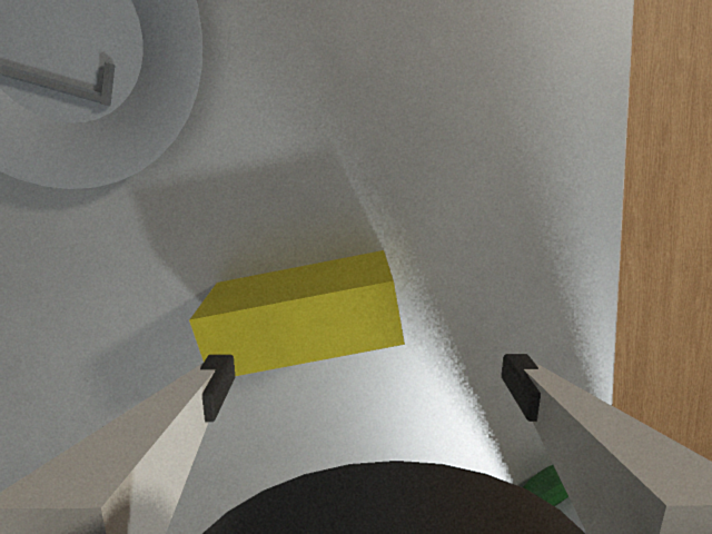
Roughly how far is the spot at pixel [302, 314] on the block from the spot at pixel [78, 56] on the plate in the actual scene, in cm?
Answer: 17.3
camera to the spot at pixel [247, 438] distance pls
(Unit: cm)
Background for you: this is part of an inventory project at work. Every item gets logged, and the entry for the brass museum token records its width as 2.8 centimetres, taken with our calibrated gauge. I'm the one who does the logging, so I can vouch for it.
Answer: 31
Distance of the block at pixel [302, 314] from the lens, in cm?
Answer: 22.4
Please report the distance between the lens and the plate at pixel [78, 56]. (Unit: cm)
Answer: 22.8
